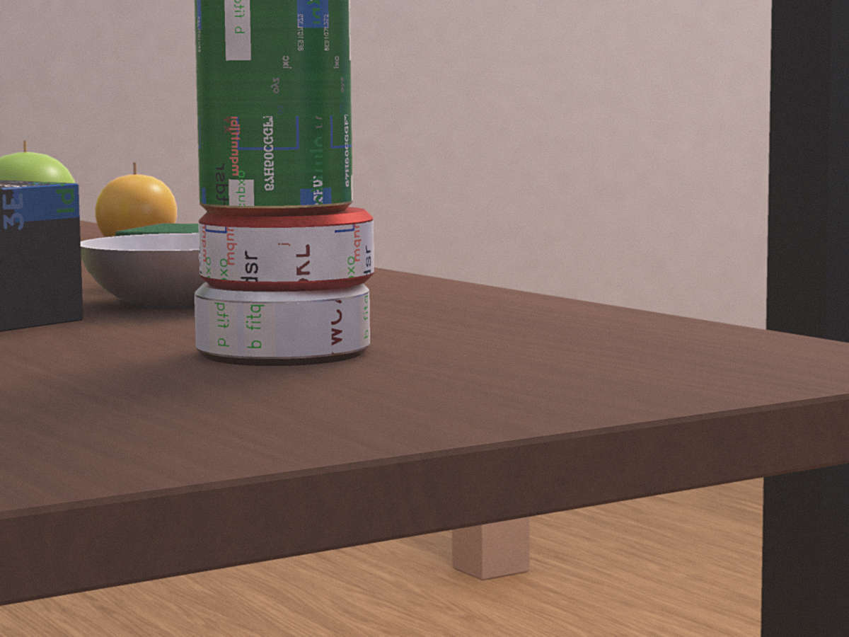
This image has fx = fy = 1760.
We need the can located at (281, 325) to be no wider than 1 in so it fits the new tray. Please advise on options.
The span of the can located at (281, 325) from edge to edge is 1.4 in.
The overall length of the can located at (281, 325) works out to 3.3 in.
